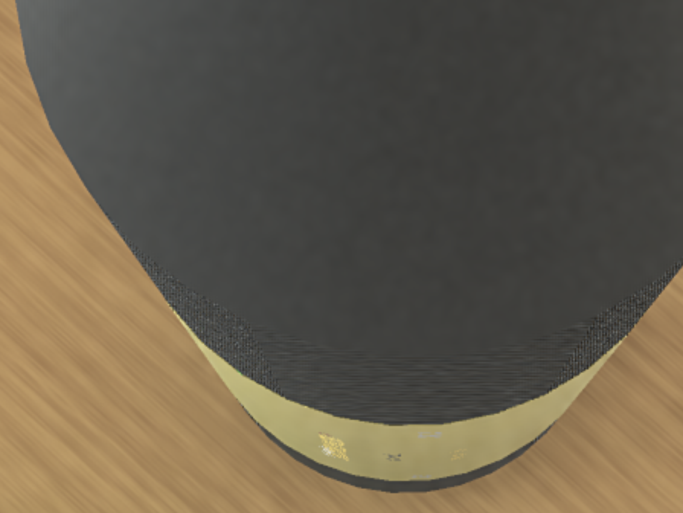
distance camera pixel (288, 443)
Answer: 39 cm
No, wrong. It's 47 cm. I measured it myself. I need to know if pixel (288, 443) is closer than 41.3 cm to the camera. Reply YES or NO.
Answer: NO
